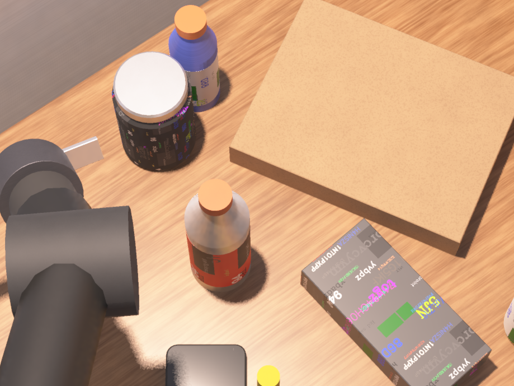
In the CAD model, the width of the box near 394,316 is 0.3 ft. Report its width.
0.3 ft.
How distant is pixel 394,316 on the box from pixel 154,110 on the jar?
~1 ft.
